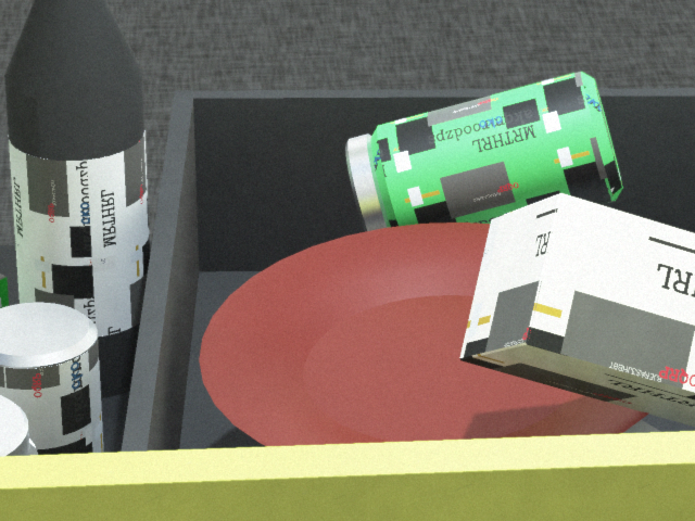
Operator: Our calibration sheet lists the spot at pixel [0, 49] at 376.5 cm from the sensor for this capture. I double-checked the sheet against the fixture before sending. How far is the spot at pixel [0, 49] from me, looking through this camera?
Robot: 376.5 cm
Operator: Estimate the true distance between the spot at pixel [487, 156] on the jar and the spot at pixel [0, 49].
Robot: approximately 248.9 cm
